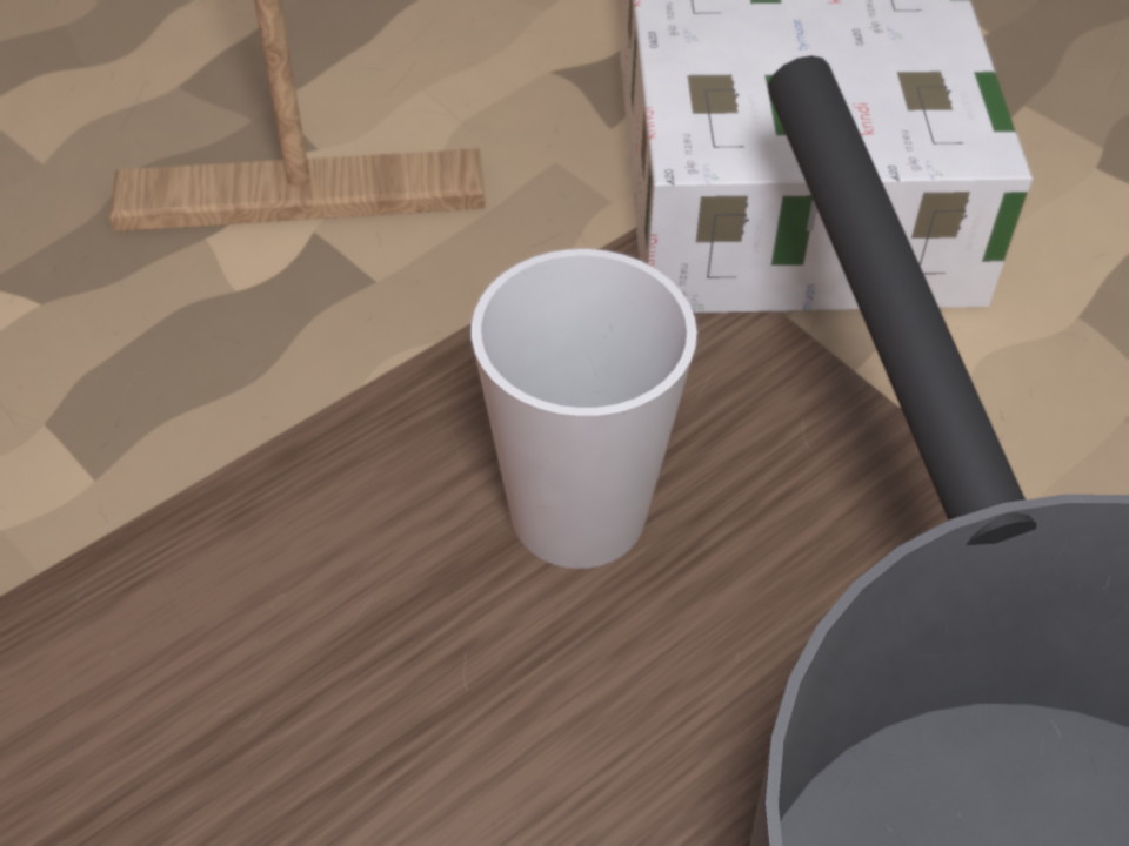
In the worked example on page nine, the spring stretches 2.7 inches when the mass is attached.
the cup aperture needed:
2.5 inches.
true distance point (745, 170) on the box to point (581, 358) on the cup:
4 inches.
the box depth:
21.8 inches.
